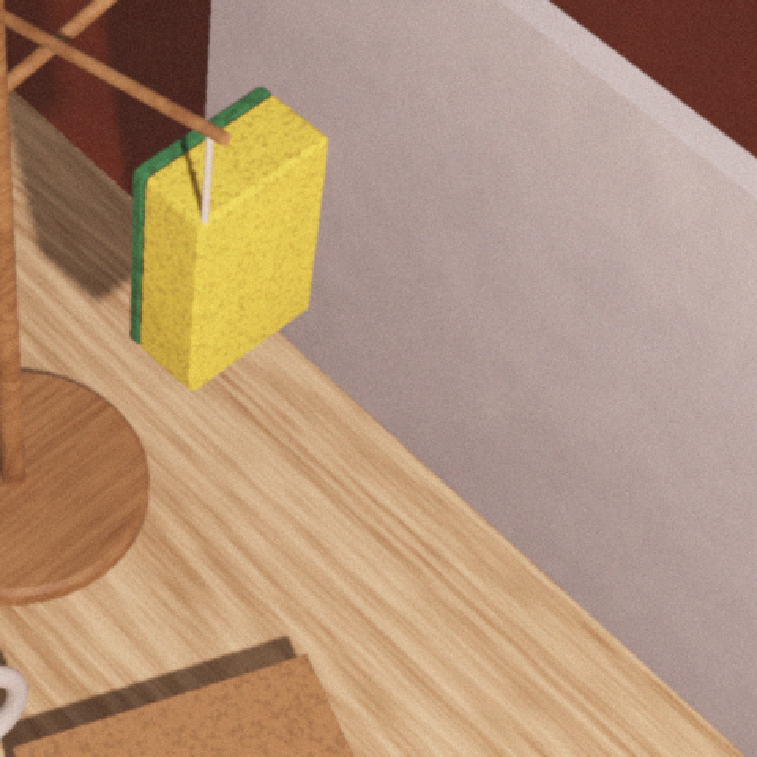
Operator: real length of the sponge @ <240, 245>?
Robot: 4.7 inches.
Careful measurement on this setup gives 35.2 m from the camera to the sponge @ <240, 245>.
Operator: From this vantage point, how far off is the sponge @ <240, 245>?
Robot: I think there's been a mix-up: it looks like 35.2 inches, not 35.2 m.
